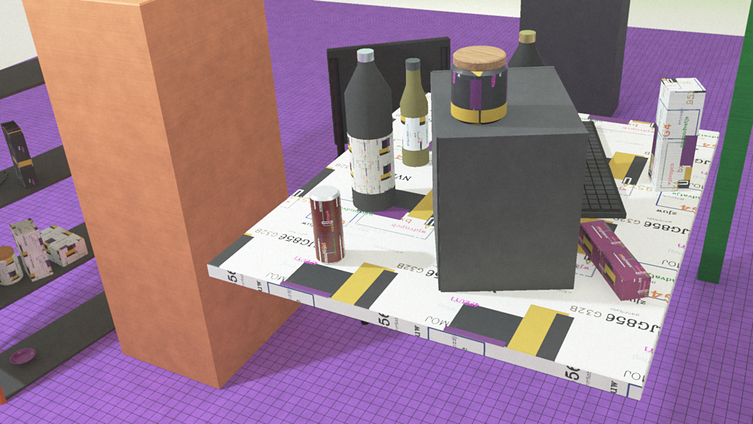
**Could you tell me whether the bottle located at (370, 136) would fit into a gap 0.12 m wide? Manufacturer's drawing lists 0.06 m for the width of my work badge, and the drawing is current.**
Yep

